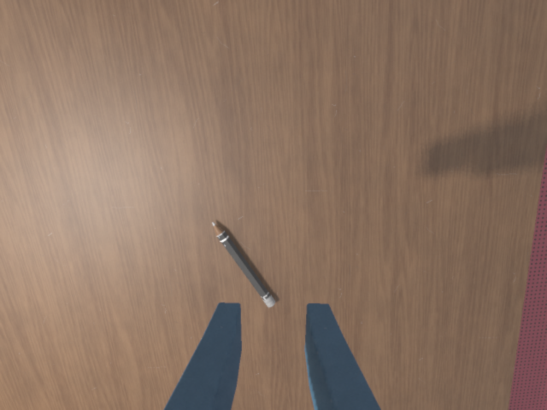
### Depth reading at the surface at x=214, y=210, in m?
Around 0.314m.

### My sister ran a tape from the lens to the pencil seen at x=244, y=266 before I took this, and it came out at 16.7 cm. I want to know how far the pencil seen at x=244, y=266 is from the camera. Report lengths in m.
The stated value is 0.167m.

